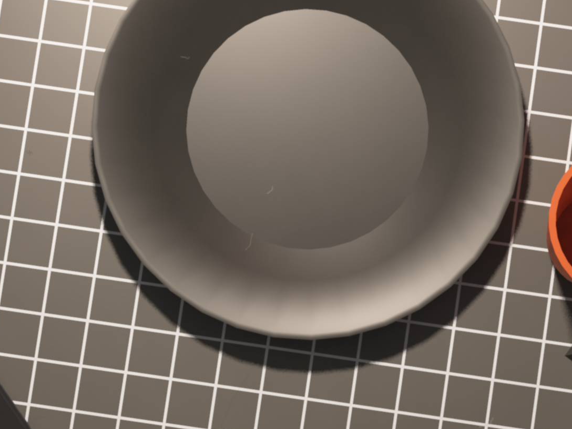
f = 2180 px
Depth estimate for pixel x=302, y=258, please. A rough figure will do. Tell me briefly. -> 103 centimetres from the camera.
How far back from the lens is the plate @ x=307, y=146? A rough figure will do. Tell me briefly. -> About 103 centimetres from the camera.
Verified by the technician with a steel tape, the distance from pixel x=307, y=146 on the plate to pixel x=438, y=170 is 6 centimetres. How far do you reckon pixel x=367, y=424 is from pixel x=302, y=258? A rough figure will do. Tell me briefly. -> It comes to 8 centimetres.
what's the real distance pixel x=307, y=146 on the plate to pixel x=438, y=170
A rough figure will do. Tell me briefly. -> From what you told me, 6 centimetres.
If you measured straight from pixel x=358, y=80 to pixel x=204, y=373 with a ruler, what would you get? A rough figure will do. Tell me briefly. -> I get 15 centimetres.
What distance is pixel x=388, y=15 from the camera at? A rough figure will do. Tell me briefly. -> That's 99 centimetres.
